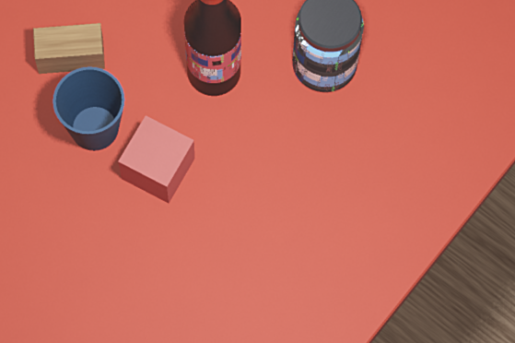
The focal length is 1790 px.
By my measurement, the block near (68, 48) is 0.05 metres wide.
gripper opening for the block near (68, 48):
0.05 metres
